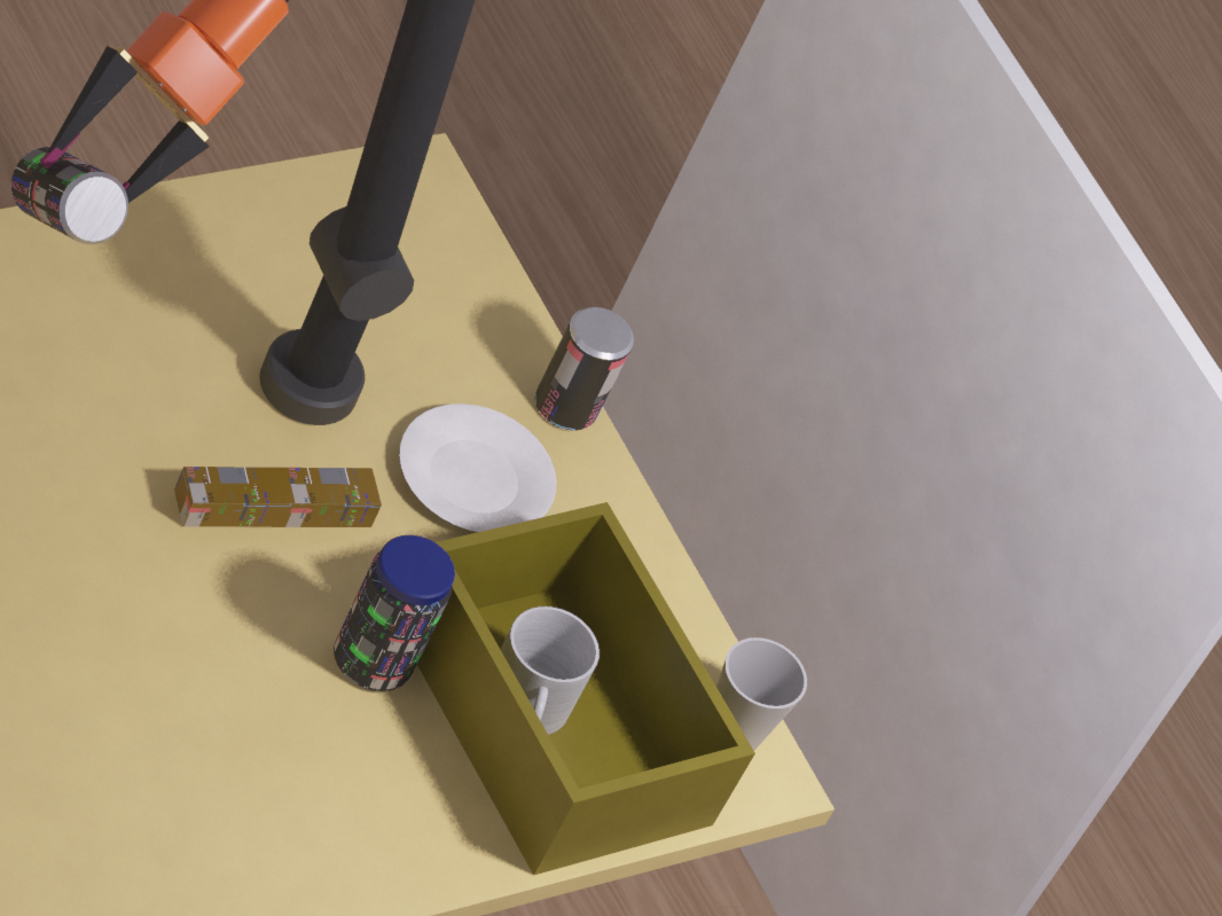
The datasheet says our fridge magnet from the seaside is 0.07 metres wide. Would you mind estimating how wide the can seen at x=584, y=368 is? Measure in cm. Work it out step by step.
Depth ≈ 471.1 cm
Edge pixels: (553, 353), (614, 383)
Span in the image = √((614 − 553)² + (383 − 353)²) = 68 px
Focal length ≈ 4800 px
Actual span = depth × span in the image ÷ focal length = 471.1 × 68 ÷ 4800 = 6.7 cm
